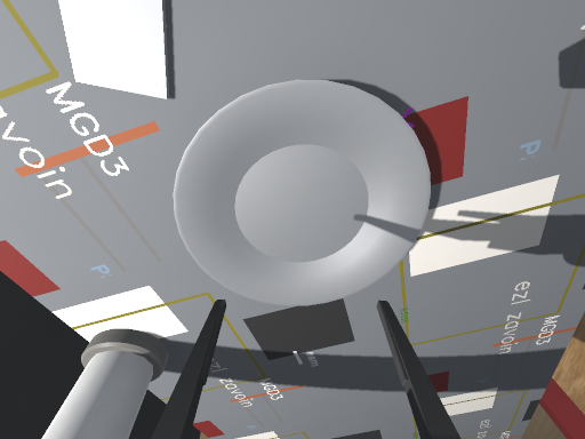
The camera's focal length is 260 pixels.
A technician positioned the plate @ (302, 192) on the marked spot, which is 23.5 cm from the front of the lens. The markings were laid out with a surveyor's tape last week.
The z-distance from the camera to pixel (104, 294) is 29.3 cm.
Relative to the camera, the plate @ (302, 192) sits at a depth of 23.5 cm.
